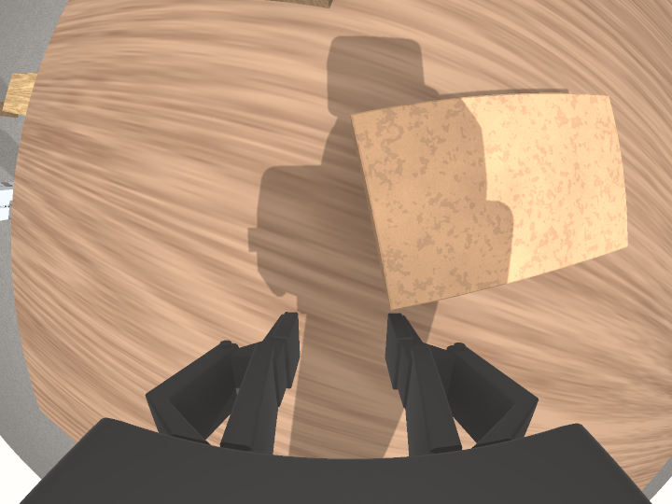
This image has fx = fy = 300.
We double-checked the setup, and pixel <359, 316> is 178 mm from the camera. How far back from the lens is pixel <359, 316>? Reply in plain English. The z-distance from the camera to pixel <359, 316> is 178 mm.
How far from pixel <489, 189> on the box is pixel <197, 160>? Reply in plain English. The straight-line distance between pixel <489, 189> on the box and pixel <197, 160> is 162 mm.
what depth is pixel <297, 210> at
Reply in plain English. The camera is separated from pixel <297, 210> by 168 mm.
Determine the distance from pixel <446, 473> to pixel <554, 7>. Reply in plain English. A straight line from pixel <446, 473> to pixel <554, 7> would be 273 mm long.
